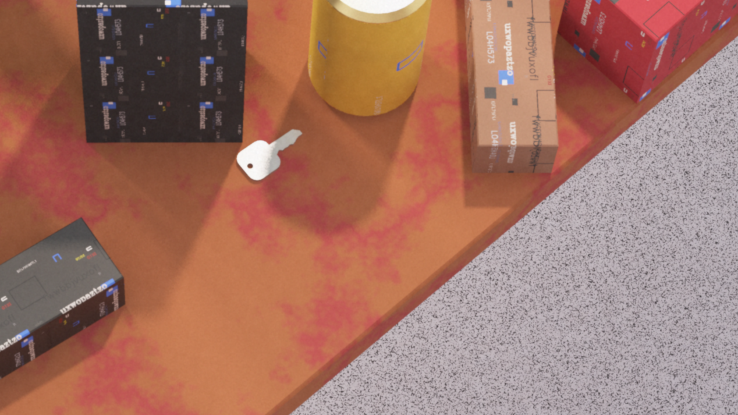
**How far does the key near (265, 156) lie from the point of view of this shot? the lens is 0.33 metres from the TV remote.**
Depth: 1.64 metres.

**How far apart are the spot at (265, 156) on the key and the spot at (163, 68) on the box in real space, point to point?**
Estimated: 0.11 metres.

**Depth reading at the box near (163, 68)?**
Depth: 1.56 metres.

